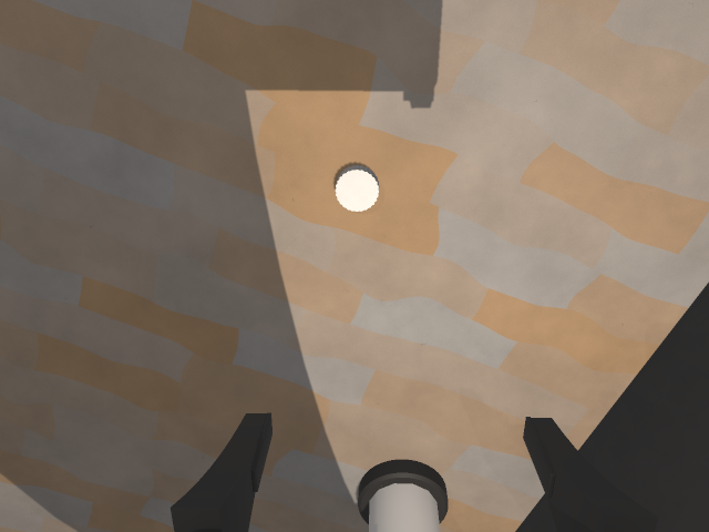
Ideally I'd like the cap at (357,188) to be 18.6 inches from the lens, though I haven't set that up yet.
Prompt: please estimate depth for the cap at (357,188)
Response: It's about 15.6 inches away.

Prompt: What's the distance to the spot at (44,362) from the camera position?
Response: About 19.6 inches from the camera.

